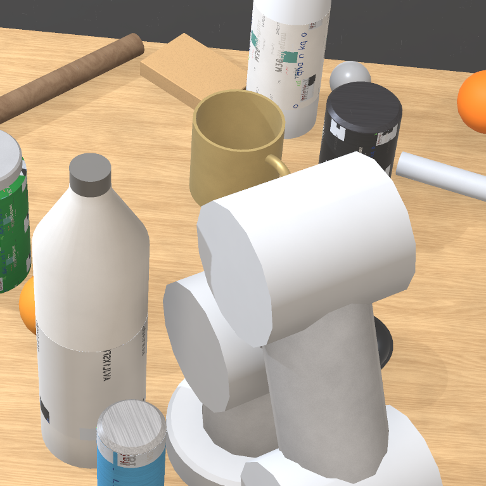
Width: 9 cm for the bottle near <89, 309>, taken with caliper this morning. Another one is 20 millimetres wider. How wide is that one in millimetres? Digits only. 110
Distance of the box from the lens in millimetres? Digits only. 1761
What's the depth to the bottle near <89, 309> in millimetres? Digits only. 1260
